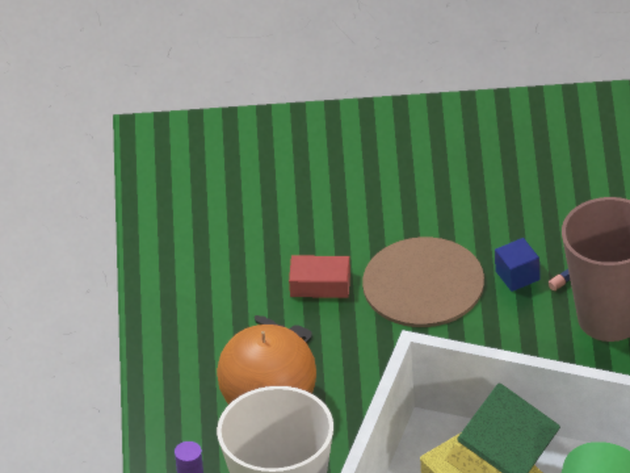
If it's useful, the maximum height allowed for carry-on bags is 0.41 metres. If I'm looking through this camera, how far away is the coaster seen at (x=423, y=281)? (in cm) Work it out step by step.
Physical size: about 9.4 cm
Edge pixels: (362, 281), (483, 281)
Size in the image = 483 - 362 = 121 px
Focal length: about 4730 px
Depth = focal length * physical size / size in the image = 4730 * 9.4 / 121 = 367.5 cm
